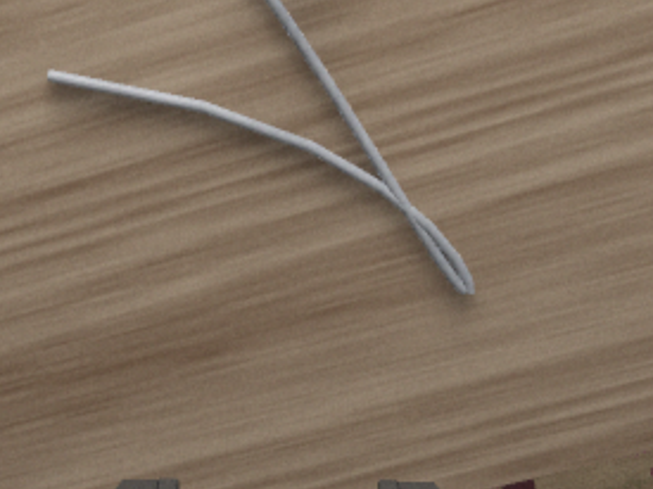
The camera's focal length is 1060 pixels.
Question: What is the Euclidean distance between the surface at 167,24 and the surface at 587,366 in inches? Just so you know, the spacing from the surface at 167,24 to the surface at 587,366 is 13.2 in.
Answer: 13.2 in

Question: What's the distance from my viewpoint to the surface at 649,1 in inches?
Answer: 22.2 in

